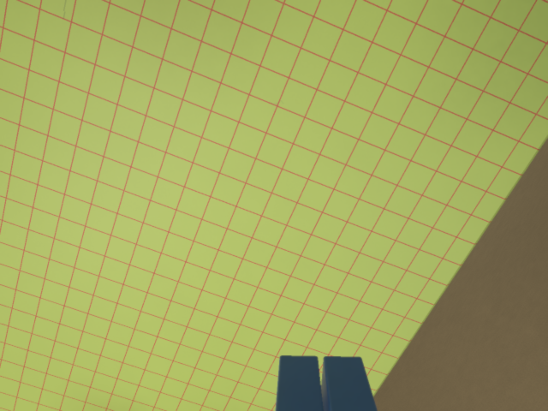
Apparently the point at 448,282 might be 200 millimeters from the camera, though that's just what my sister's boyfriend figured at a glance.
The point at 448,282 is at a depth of 233 millimeters.
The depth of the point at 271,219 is 222 millimeters.
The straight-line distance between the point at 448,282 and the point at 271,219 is 91 millimeters.
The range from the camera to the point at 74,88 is 200 millimeters.
